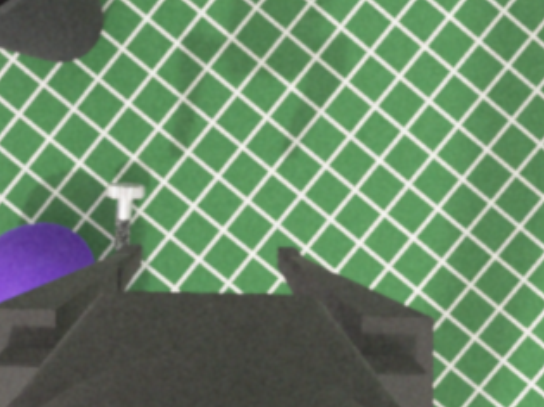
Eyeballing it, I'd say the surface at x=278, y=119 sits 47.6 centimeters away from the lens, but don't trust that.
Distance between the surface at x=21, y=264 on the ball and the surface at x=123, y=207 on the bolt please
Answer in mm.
about 62 mm
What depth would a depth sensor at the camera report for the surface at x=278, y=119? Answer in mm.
about 218 mm
